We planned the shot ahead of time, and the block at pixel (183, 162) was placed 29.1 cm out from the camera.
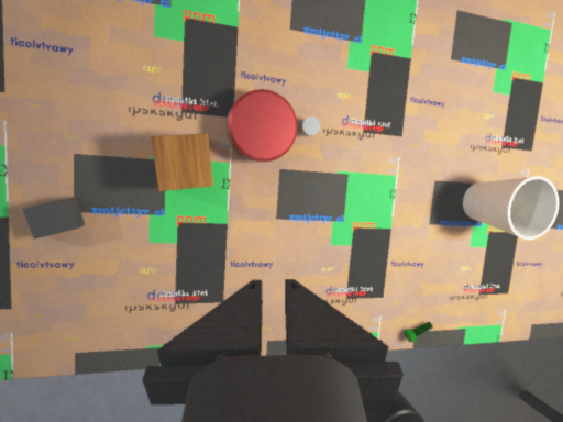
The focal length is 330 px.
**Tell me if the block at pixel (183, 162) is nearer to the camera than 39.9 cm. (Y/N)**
Y

